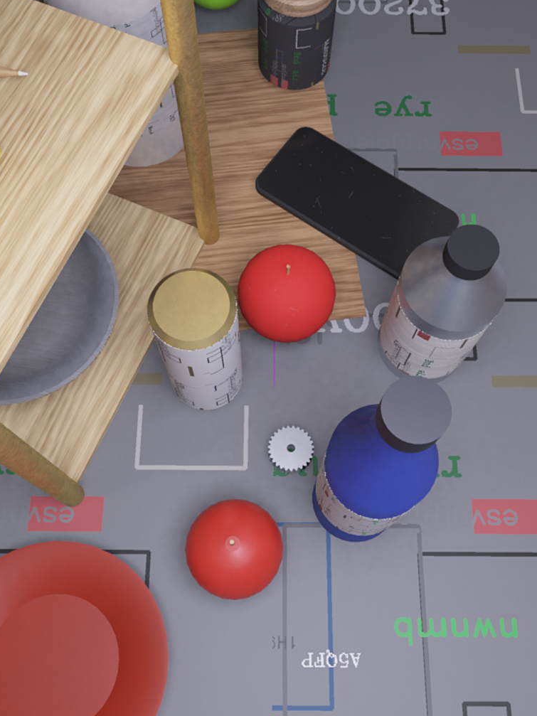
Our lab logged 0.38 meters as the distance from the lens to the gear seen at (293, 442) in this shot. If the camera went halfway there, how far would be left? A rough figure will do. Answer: It works out to 0.19 meters.
